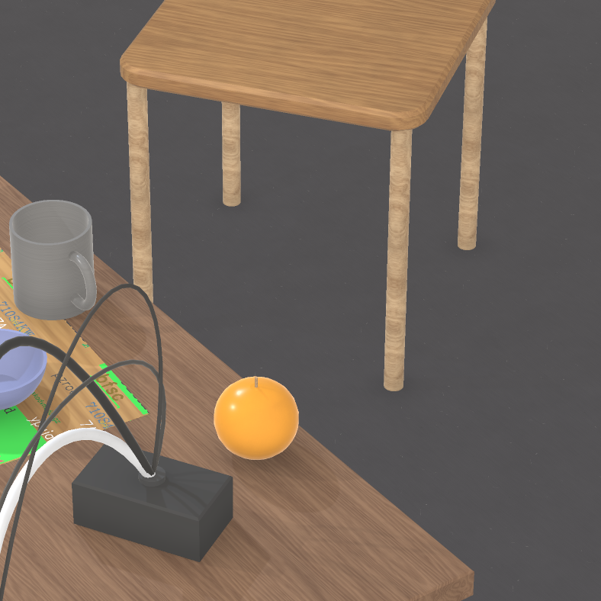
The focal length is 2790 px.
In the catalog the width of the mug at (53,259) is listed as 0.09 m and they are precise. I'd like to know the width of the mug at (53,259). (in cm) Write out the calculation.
Actual size = 9.0 cm, as given
No estimate is needed, so the answer is 9.0 cm.
